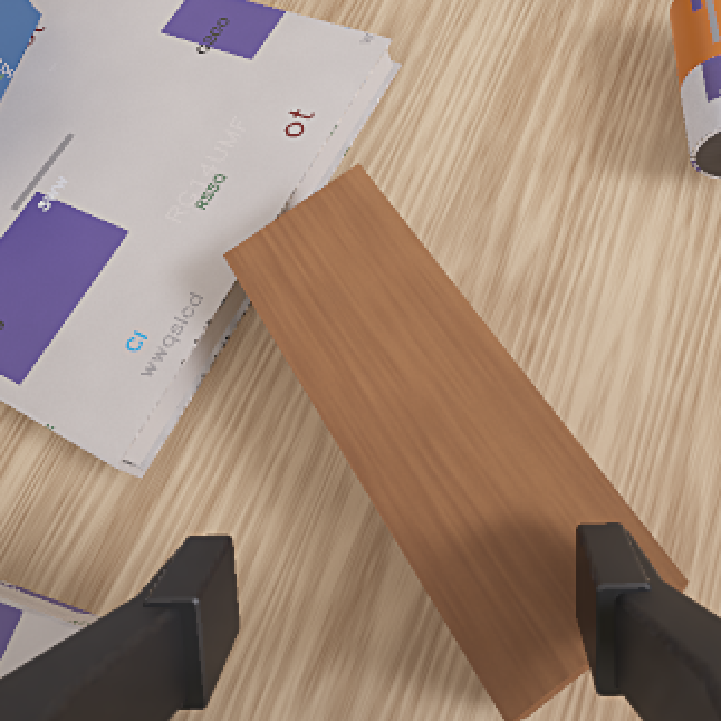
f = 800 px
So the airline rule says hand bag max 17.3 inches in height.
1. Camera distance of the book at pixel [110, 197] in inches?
That's 9.6 inches.
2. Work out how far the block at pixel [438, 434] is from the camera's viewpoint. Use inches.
6.6 inches or so.
